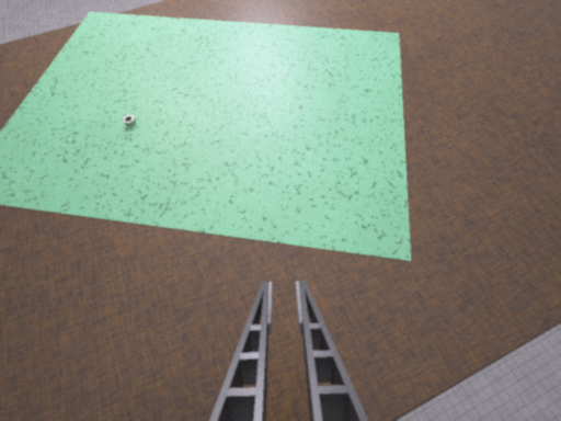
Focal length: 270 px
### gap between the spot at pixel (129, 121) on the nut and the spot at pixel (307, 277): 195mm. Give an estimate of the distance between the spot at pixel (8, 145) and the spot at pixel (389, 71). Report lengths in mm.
340

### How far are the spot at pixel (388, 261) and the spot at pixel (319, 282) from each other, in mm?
48

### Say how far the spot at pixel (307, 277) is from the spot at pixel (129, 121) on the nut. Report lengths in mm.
195

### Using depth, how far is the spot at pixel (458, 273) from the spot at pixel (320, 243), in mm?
90

